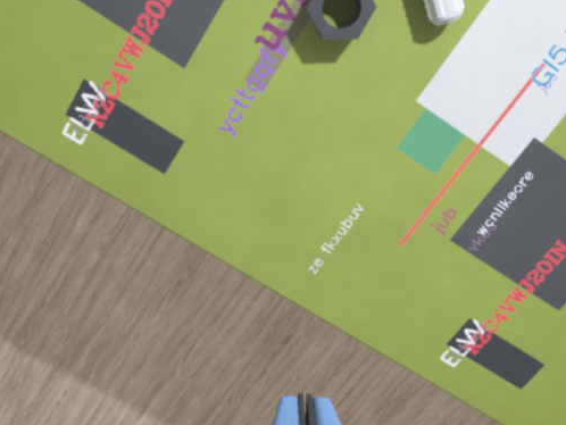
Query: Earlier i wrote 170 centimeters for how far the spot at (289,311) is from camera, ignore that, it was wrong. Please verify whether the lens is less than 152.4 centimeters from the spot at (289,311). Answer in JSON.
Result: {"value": true}
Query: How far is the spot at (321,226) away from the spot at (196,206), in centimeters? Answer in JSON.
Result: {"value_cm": 9.7}
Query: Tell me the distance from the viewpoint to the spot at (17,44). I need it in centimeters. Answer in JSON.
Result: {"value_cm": 32.9}
